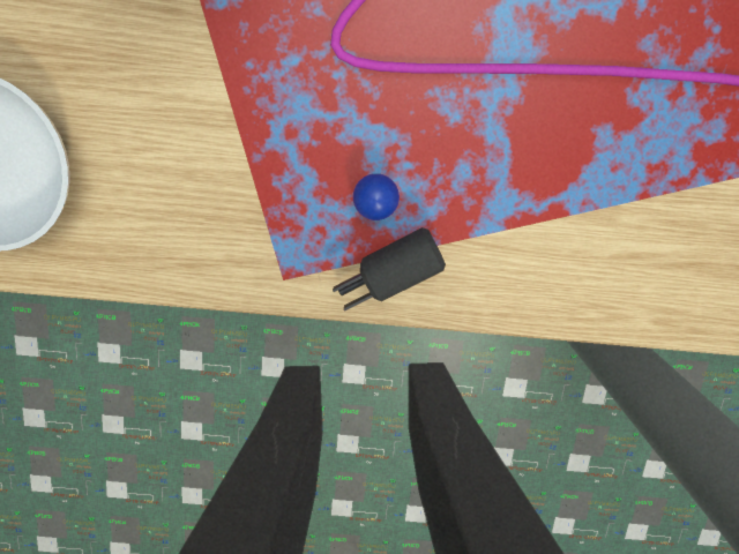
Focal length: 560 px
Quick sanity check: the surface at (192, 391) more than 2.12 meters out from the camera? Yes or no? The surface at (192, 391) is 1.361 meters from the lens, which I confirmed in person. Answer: no
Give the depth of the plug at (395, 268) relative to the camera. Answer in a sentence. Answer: The camera depth at the plug at (395, 268) is 0.365 meters.
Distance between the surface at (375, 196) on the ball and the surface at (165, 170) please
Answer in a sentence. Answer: The straight-line distance between the surface at (375, 196) on the ball and the surface at (165, 170) is 0.149 meters.
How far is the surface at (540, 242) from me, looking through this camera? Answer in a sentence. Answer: Measured from the camera, the surface at (540, 242) is 0.398 meters away.
